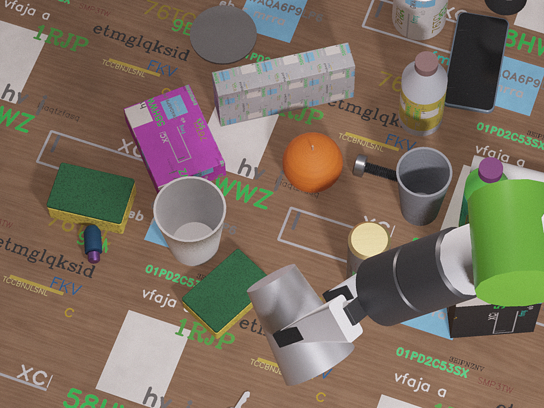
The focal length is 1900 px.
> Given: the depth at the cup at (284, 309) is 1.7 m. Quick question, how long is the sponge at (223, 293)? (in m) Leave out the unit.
0.09
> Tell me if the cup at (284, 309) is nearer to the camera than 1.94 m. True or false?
true
